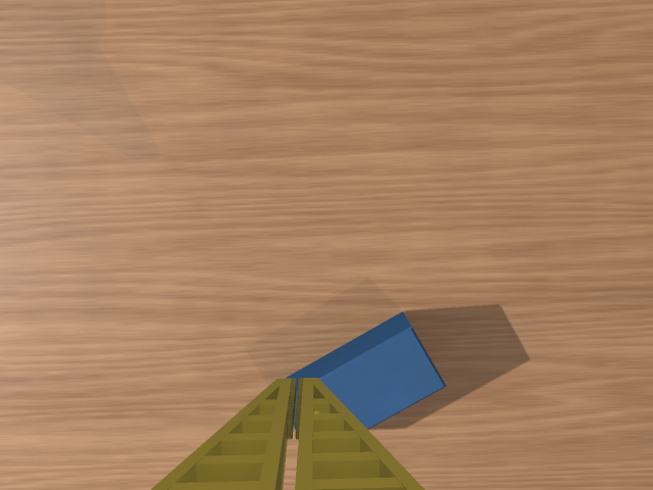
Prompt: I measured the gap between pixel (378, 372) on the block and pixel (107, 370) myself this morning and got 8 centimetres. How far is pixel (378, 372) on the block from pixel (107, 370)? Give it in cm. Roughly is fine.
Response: 8 centimetres

